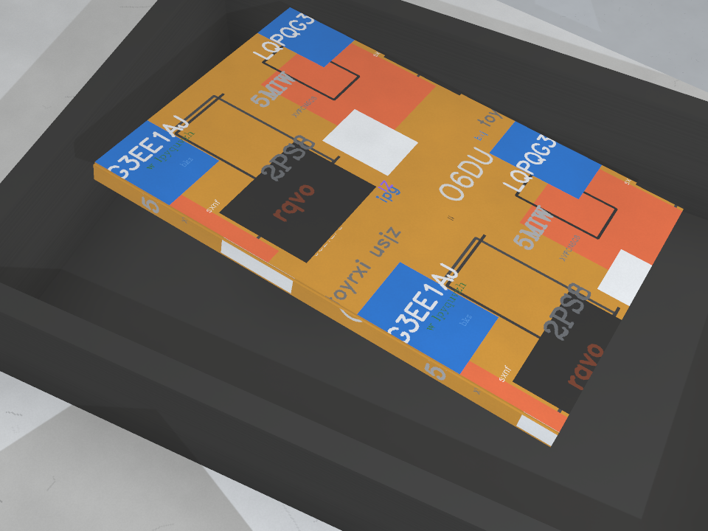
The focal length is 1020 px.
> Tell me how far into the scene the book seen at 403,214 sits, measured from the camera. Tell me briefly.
470mm.
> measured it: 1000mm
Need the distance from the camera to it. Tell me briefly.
The stated value is 1000mm.
